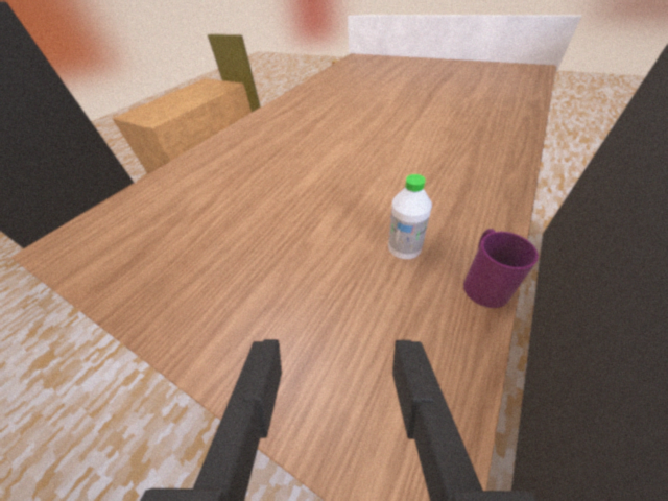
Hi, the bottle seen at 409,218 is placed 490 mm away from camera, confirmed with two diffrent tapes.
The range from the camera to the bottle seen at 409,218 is 490 mm.
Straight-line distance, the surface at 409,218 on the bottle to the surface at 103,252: 689 mm.
